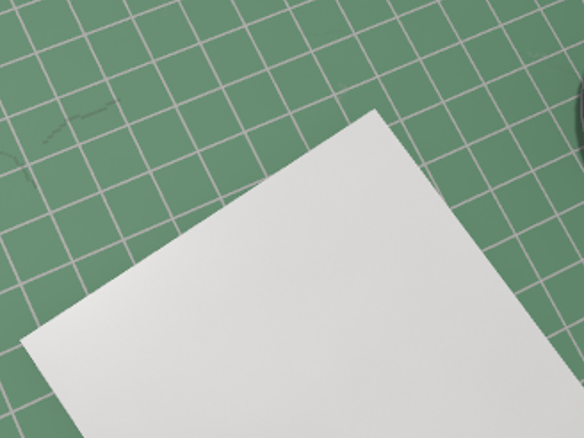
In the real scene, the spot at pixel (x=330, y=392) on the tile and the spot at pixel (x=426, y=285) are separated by 0.034 m, point to point.
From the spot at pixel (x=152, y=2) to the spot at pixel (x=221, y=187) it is 0.05 m.
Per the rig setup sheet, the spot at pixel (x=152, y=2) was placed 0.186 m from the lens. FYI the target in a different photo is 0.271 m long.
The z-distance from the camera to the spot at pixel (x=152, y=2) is 0.186 m.
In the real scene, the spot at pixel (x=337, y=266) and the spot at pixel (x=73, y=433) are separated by 0.077 m, point to point.
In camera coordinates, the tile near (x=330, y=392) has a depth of 0.165 m.
